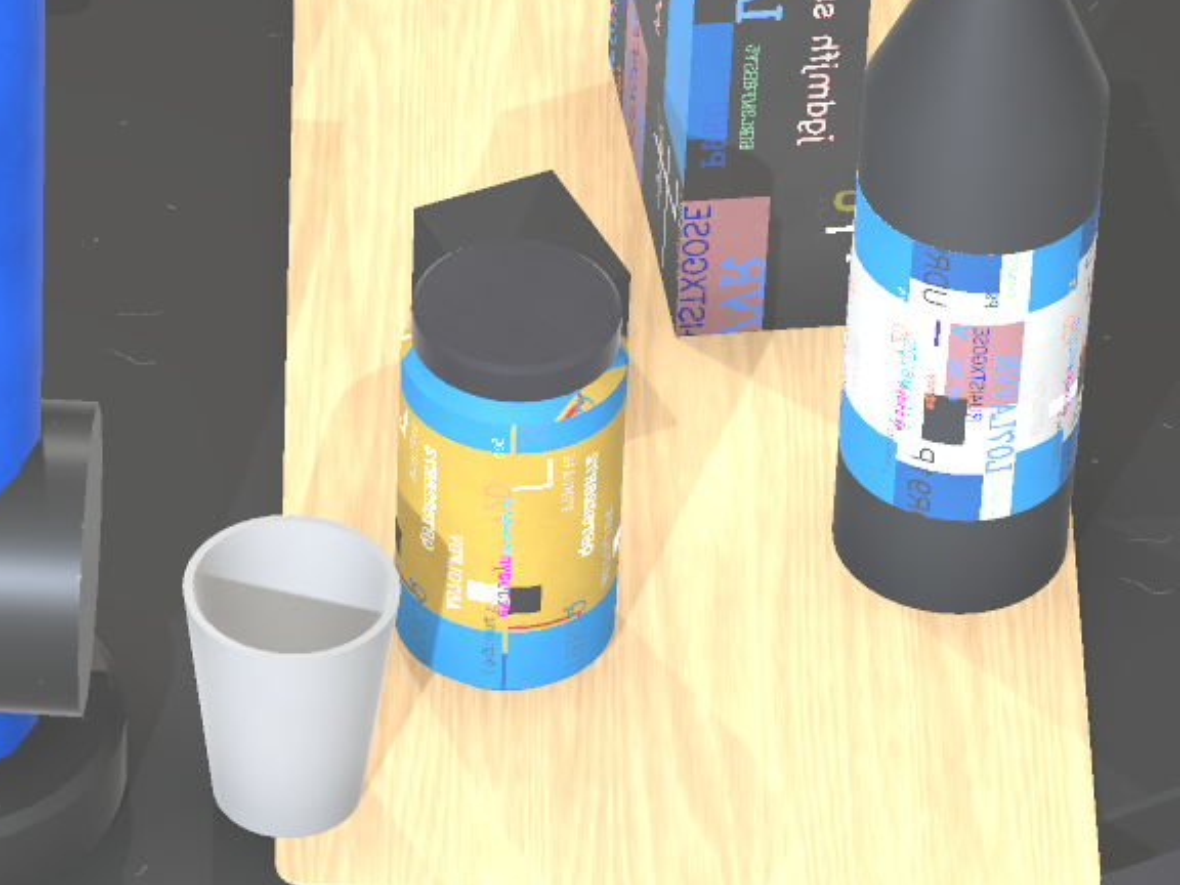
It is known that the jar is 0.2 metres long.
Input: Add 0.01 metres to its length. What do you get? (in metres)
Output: 0.21 metres
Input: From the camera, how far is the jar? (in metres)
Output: 3.81 metres
